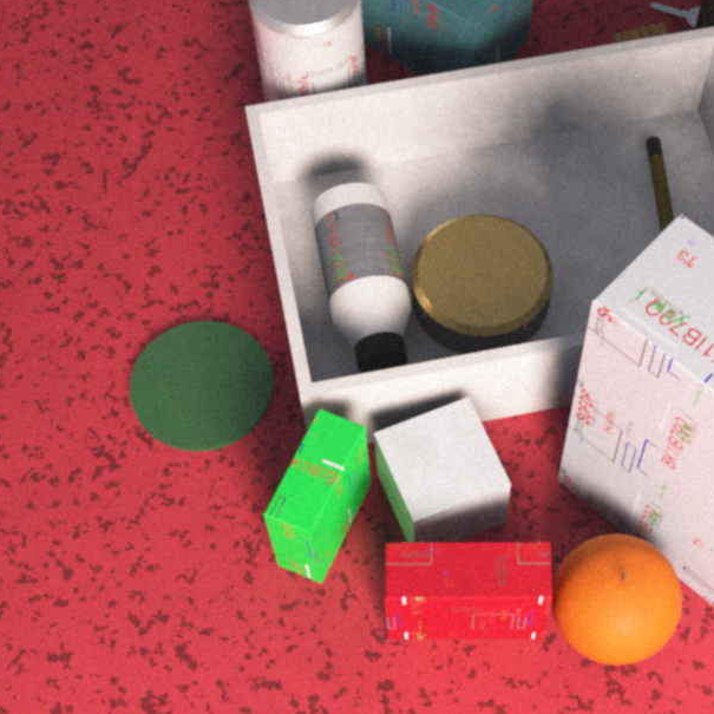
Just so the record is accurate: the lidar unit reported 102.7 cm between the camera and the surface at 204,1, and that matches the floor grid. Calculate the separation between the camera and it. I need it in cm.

102.7 cm

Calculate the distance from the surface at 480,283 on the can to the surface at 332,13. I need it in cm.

17.9 cm

